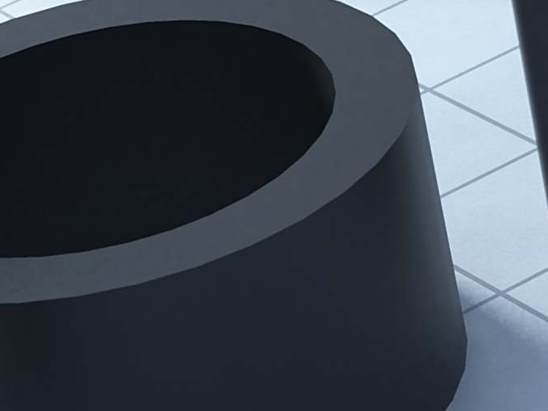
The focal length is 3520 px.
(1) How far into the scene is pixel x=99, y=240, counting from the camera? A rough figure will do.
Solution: Around 60 centimetres.
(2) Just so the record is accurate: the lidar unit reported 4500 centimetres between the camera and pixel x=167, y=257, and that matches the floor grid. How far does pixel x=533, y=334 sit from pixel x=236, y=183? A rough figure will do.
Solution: Around 6 centimetres.
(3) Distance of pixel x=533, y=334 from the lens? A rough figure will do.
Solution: Around 57 centimetres.
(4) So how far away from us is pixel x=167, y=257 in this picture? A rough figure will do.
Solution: It looks closer to 51 centimetres, so I'd double-check that 4500 centimetres.
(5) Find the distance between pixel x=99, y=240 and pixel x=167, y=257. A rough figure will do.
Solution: Around 9 centimetres.
